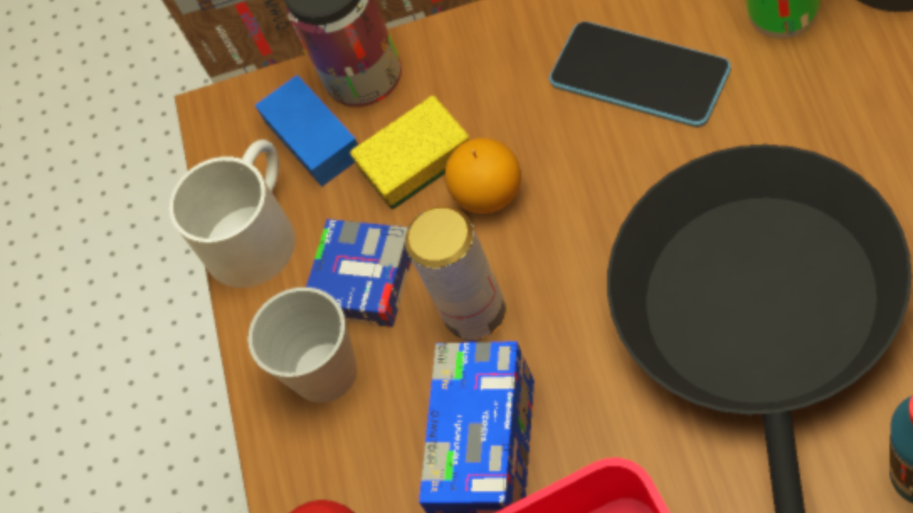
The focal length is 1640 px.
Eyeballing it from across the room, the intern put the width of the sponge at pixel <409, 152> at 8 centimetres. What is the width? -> 6 centimetres
